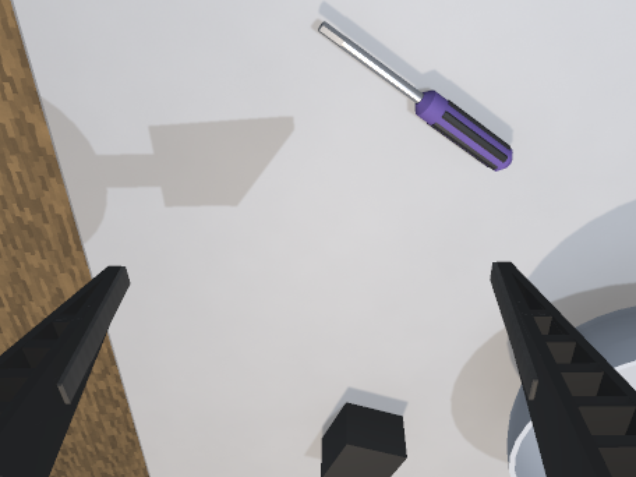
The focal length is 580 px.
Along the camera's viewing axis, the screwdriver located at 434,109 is 228 mm out.
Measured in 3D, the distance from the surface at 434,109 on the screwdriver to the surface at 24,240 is 1373 mm.
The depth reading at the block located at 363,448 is 344 mm.
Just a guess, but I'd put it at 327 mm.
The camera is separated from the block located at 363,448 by 344 mm.
